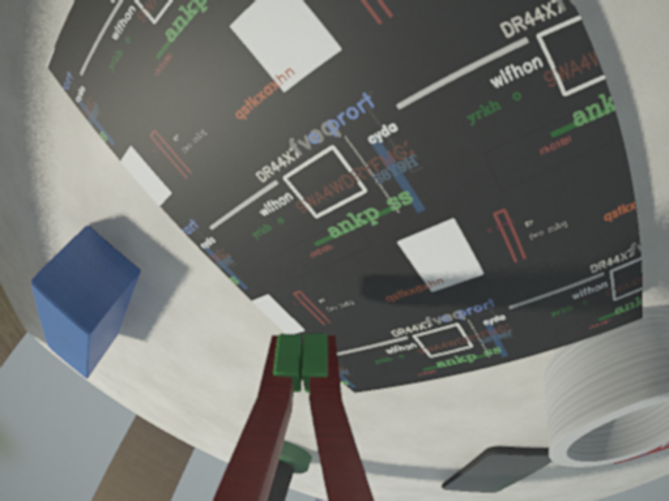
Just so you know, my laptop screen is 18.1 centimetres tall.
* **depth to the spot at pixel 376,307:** 13.2 centimetres.
